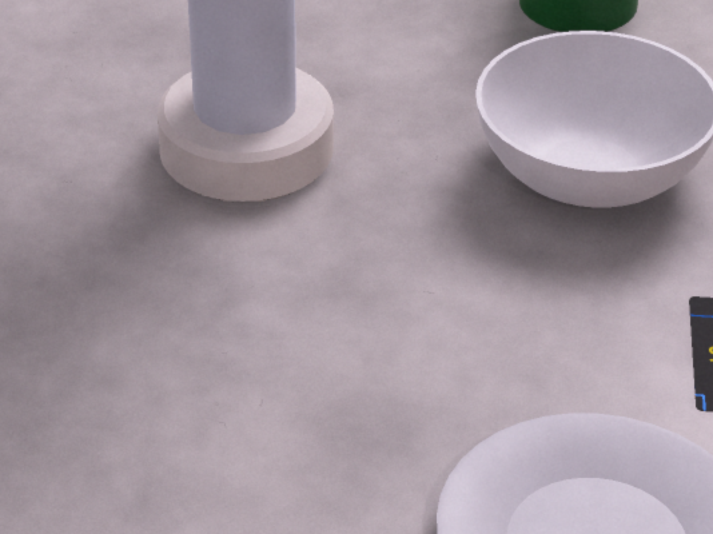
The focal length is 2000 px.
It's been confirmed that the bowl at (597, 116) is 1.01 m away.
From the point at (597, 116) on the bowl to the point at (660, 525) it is 0.27 m.
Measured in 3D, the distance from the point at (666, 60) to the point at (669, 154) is 0.05 m.
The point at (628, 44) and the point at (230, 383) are 0.28 m apart.
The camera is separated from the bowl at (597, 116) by 1.01 m.
